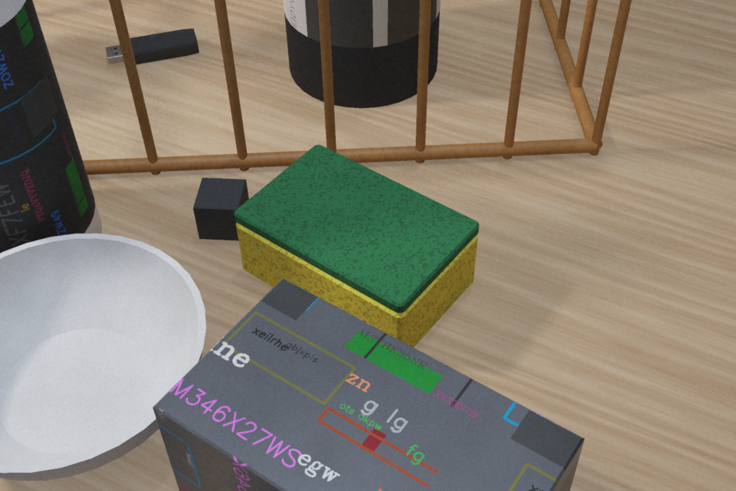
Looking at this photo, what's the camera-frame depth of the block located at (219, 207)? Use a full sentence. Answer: The distance from the camera to the block located at (219, 207) is 43.1 cm.
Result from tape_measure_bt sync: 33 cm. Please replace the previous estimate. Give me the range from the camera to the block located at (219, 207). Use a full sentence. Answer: The distance from the camera to the block located at (219, 207) is 33 cm.
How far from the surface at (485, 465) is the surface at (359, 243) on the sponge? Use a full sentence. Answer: In the real scene, the surface at (359, 243) on the sponge and the surface at (485, 465) are separated by 10.6 cm, point to point.
